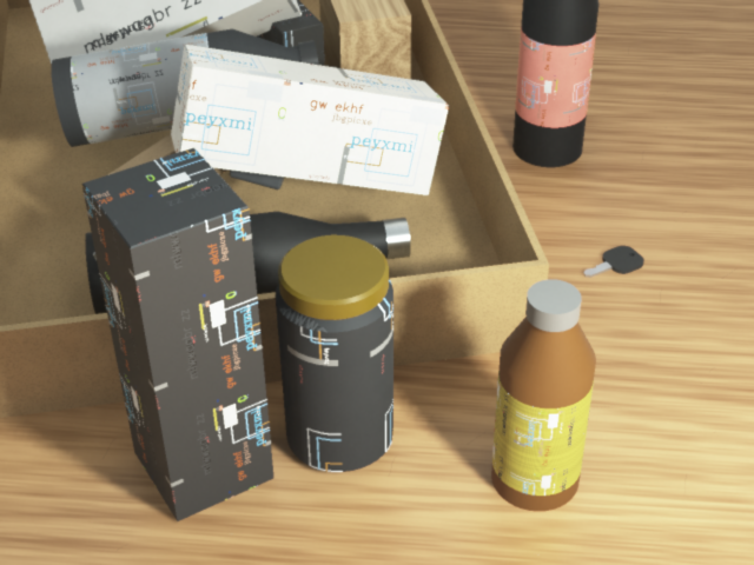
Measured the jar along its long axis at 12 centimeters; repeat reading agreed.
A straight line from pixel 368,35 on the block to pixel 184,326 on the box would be 38.4 centimeters long.
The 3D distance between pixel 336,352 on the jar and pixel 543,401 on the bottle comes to 9.6 centimeters.
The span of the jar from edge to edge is 5.3 centimeters.
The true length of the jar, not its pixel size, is 12 centimeters.
